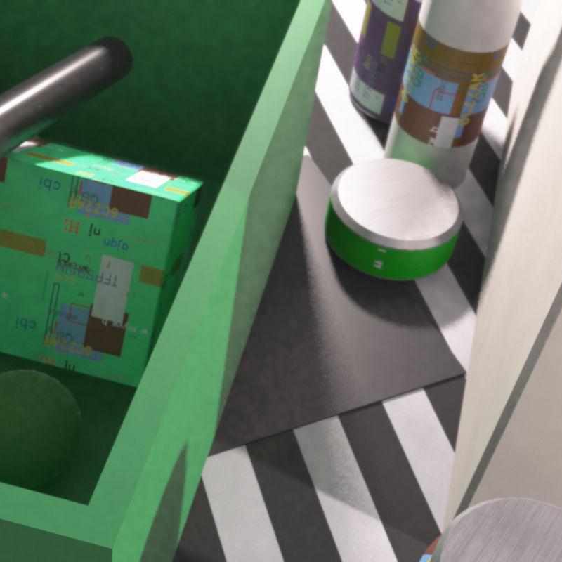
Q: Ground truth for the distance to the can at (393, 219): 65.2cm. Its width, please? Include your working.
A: Distance from the camera = 65.2 cm (as stated)
Edges: (329, 198), (455, 240)
Size in the image = √((455 - 329)² + (240 - 198)²) = 133 px
Focal length ≈ 1050 px
True size = distance from the camera · size in the image / focal length = 65.2 · 133 / 1050 = 8.3 cm
